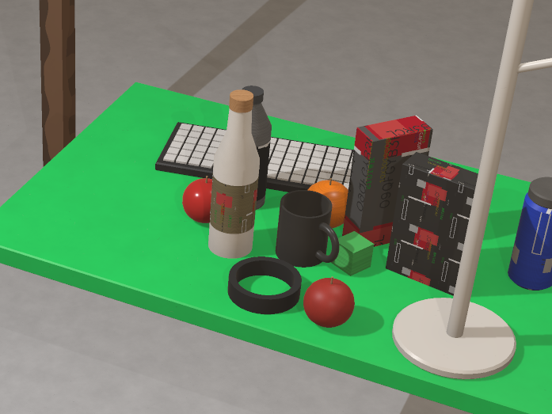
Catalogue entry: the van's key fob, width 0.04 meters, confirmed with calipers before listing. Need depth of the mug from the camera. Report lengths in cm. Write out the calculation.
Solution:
Physical size ≈ 7.4 cm
Edges: (277, 228), (332, 228)
Size in the image = 332 - 277 = 55 px
Focal length ≈ 1330 px
Distance = focal length × physical size / size in the image = 1330 × 7.4 / 55 = 178.9 cm
